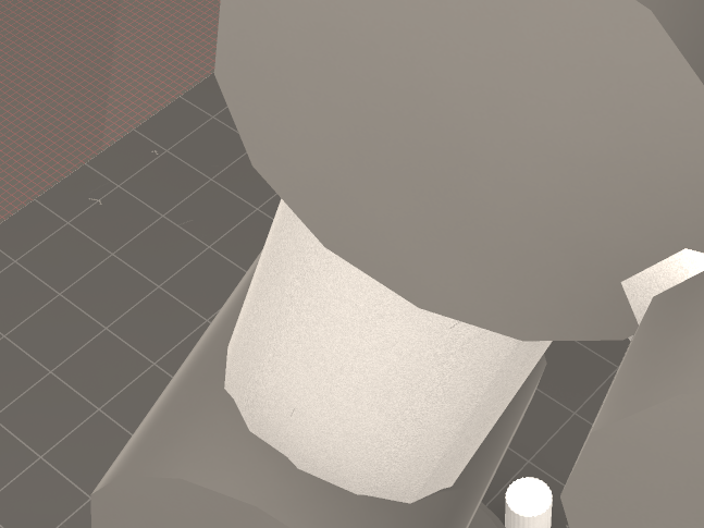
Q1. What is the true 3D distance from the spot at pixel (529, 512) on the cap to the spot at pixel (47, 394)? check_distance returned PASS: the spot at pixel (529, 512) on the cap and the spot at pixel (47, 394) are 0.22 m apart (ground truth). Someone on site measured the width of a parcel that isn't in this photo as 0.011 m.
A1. 0.22 m

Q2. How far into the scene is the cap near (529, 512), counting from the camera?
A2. about 0.59 m

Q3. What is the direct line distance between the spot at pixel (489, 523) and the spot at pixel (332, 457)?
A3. about 0.184 m

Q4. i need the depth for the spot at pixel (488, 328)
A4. about 0.308 m

